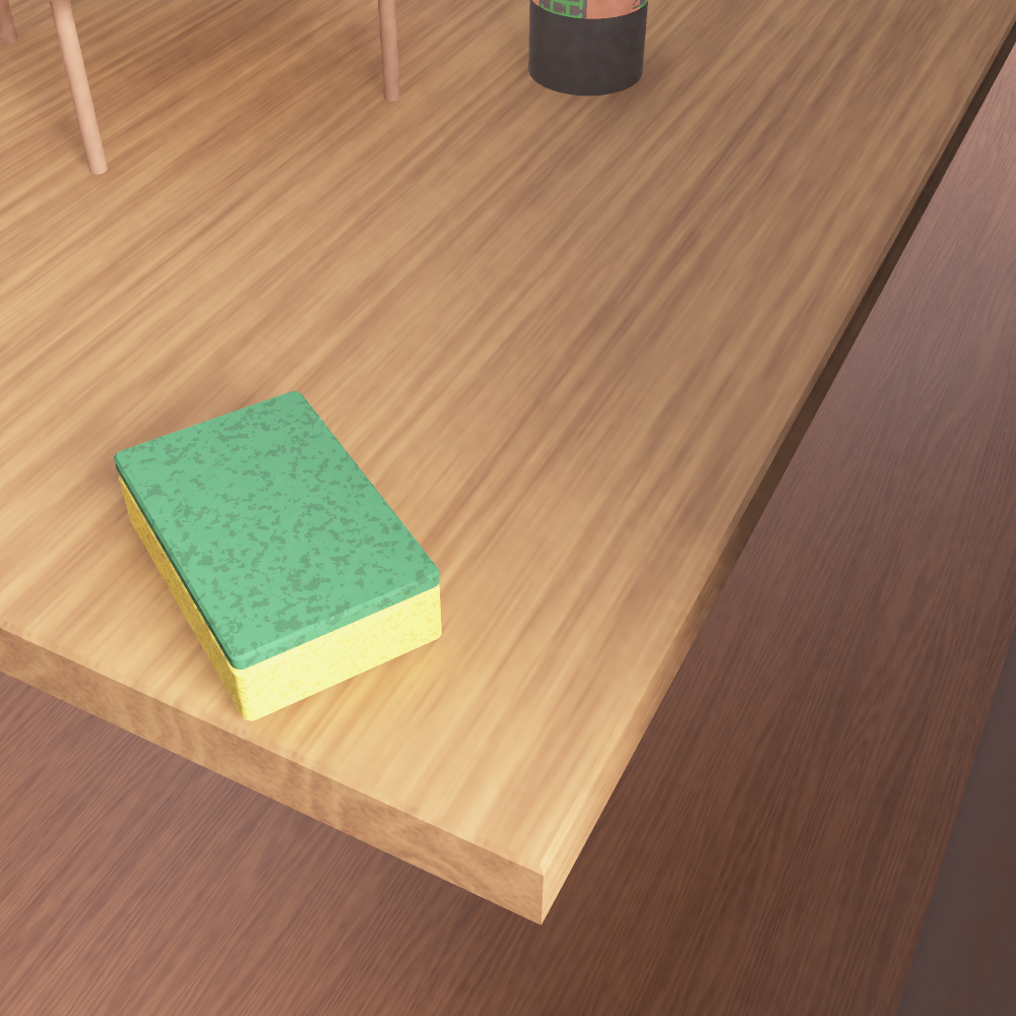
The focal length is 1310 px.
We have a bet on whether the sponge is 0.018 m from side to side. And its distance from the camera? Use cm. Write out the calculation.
Physical size: about 6.9 cm
Edges: (177, 602), (375, 489)
Apparent size = sqrt((375 - 177)^2 + (602 - 489)^2) = 228 px
Depth = focal length * physical size / apparent size = 1310 * 6.9 / 228 = 39.6 cm
